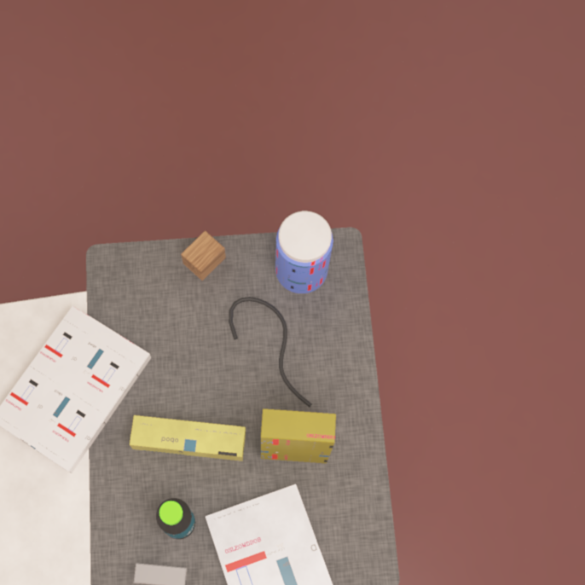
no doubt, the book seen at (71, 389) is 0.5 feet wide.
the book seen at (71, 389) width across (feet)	0.5
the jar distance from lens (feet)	4.6
